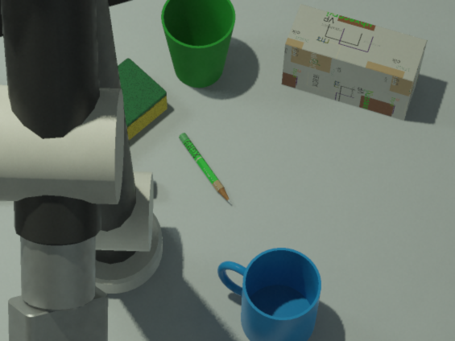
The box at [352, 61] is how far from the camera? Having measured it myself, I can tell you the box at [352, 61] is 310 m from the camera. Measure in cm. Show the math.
310 m can't be right, so I'll go by the picture.
Physical size ≈ 16.4 cm
Opposite edges: (285, 42), (416, 80)
Apparent size = sqrt((416 - 285)^2 + (80 - 42)^2) = 136 px
Focal length ≈ 1450 px
Depth = focal length * physical size / apparent size = 1450 * 16.4 / 136 = 174.9 cm
